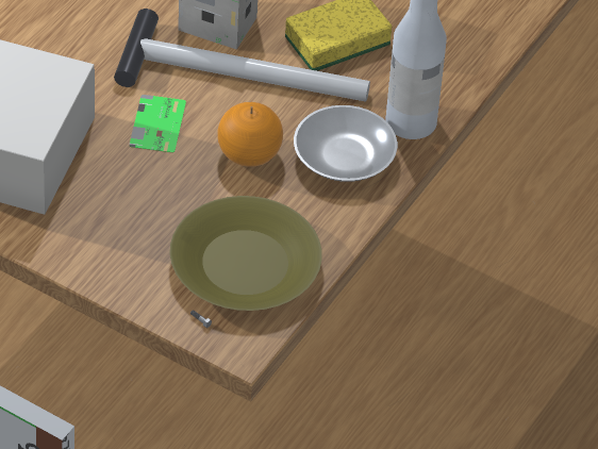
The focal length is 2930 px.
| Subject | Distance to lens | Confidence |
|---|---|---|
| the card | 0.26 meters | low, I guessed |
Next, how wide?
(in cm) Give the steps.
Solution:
Depth ~ 343.1 cm
Opposite edges: (135, 118), (178, 128)
Size in the image = sqrt((178 - 135)**2 + (128 - 118)**2) = 44 px
Real size = depth * size in the image / focal length = 343.1 * 44 / 2930 = 5.2 cm
